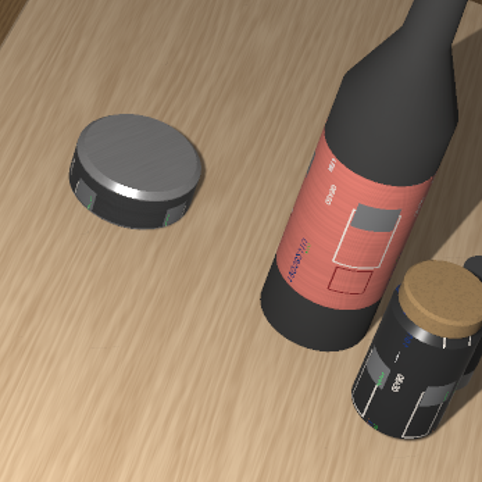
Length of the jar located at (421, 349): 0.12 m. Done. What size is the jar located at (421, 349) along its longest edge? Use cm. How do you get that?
Physical size ≈ 12.0 cm (your figure)
No estimate is needed, so the answer is 12.0 cm.
